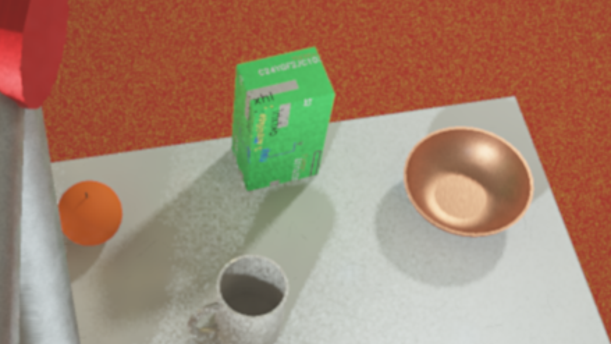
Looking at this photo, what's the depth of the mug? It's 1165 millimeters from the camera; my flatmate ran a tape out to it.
1165 millimeters.
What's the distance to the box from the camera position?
1109 millimeters.
